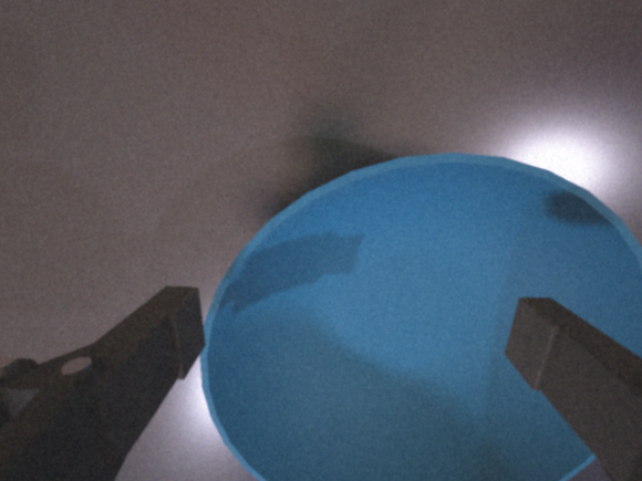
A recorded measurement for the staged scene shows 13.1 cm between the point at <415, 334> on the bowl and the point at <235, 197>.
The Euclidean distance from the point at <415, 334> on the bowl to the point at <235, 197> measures 13.1 cm.
